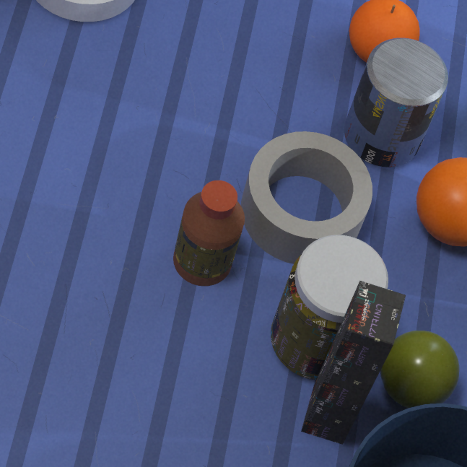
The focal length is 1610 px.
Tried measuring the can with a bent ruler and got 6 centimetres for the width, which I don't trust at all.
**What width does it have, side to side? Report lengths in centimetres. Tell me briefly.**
7 centimetres

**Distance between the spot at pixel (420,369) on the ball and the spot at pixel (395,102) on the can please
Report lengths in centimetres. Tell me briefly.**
It comes to 24 centimetres.

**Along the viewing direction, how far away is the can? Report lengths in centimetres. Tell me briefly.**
141 centimetres, roughly.

